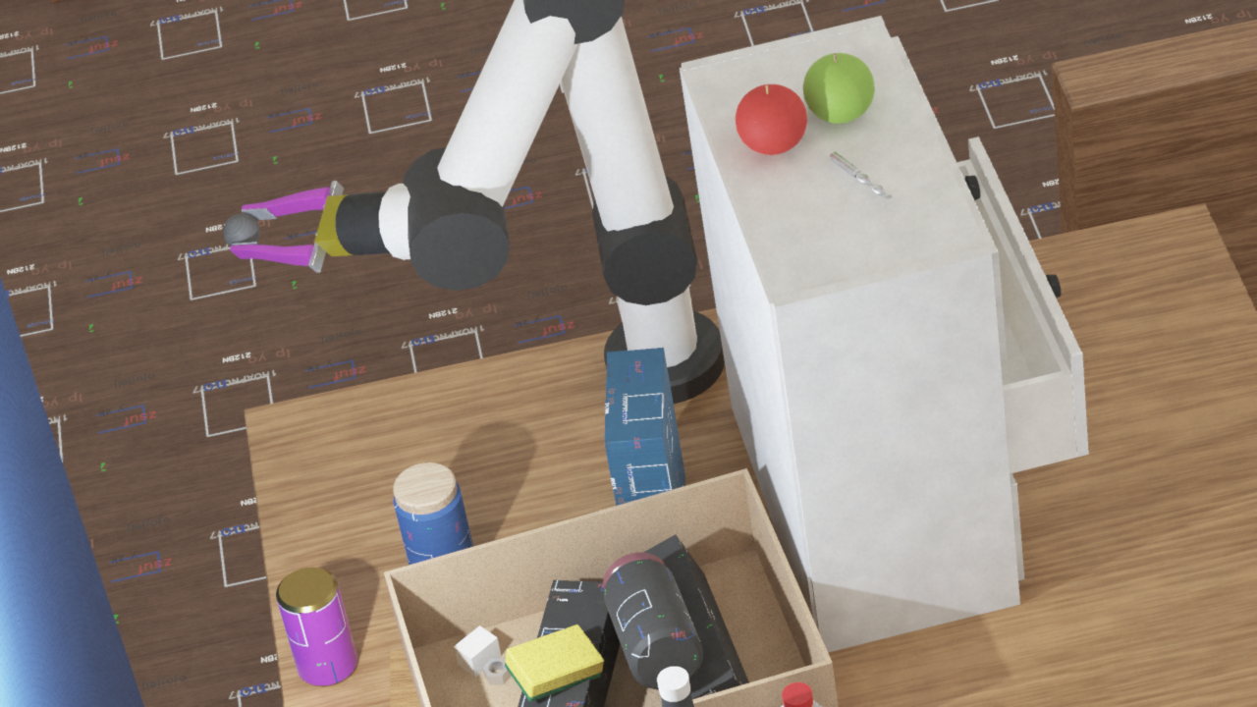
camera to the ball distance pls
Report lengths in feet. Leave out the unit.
12.4

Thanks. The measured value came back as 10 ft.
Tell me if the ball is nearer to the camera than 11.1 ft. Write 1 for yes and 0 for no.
1

